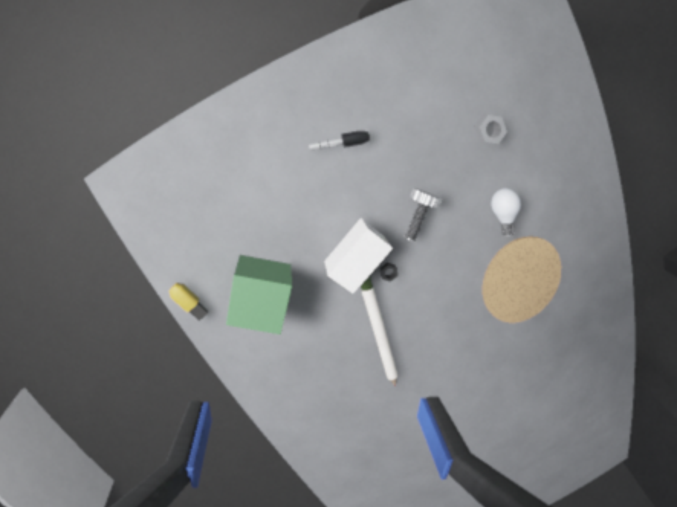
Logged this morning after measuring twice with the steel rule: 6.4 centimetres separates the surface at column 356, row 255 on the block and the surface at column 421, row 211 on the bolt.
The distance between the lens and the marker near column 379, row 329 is 37.7 centimetres.
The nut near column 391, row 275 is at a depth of 36.6 centimetres.
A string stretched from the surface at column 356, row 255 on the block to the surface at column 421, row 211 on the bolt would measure 6.4 centimetres.
